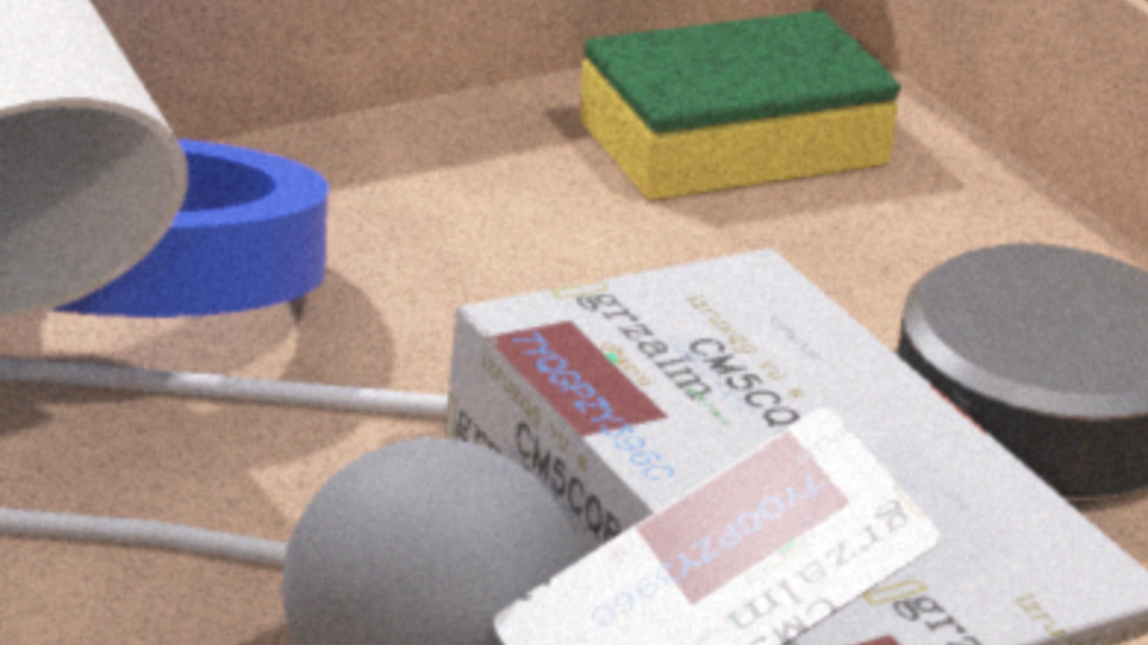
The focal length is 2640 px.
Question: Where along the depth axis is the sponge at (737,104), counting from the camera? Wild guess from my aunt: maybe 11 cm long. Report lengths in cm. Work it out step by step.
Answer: Physical size ≈ 9.9 cm
Endpoints: (587, 123), (900, 84)
Size in pixels = √((900 - 587)² + (123 - 84)²) = 315 px
Distance = focal length × physical size / size in pixels = 2640 × 9.9 / 315 = 83.0 cm
